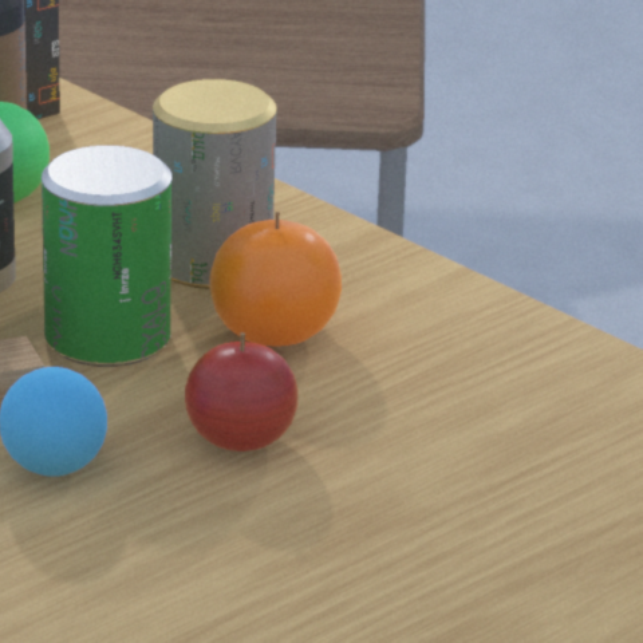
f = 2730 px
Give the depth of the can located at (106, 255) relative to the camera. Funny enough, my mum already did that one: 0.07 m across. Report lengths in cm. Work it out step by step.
Physical span = 7.0 cm (your figure)
Endpoints: (43, 256), (170, 256)
Span in the image = 170 - 43 = 127 px
Depth = focal length · physical span / span in the image = 2730 · 7.0 / 127 = 150.5 cm
